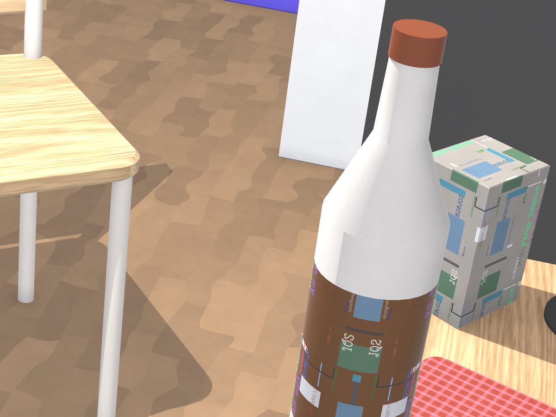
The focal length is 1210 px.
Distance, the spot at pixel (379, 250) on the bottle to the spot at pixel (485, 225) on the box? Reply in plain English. Taking depth into account, the spot at pixel (379, 250) on the bottle and the spot at pixel (485, 225) on the box are 26.1 centimetres apart.
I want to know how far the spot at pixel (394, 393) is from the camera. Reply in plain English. The spot at pixel (394, 393) sits 73.2 centimetres from the camera.
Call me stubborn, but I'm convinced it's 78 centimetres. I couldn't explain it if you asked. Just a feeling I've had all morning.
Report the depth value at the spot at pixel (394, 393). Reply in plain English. The camera sees the spot at pixel (394, 393) at a depth of 73.2 centimetres.
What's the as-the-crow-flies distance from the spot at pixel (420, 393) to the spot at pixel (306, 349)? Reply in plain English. The straight-line distance between the spot at pixel (420, 393) and the spot at pixel (306, 349) is 16.7 centimetres.
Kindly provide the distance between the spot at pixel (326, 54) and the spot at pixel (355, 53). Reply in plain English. The vector from the spot at pixel (326, 54) to the spot at pixel (355, 53) has a length of 6.4 centimetres.
